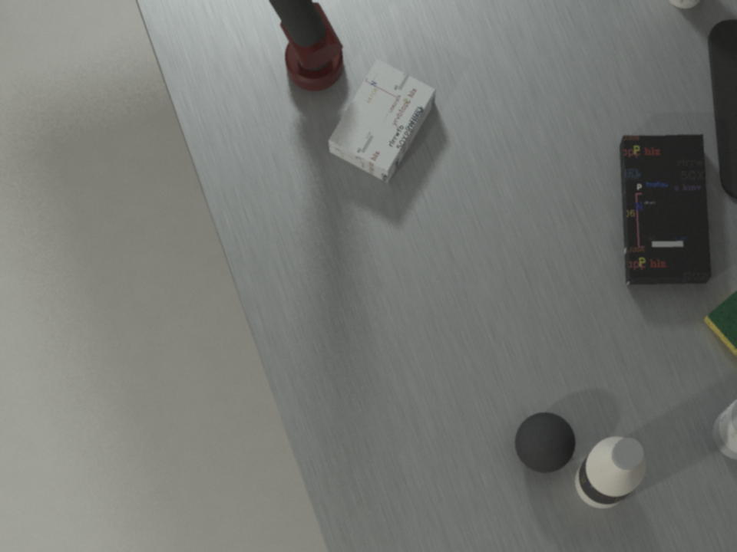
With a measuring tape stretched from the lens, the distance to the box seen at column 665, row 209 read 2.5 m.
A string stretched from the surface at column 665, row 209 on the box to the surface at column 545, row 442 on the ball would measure 0.38 m.
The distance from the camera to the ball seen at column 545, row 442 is 2.39 m.
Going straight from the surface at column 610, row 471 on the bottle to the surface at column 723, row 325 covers 0.34 m.
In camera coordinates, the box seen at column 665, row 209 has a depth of 2.5 m.
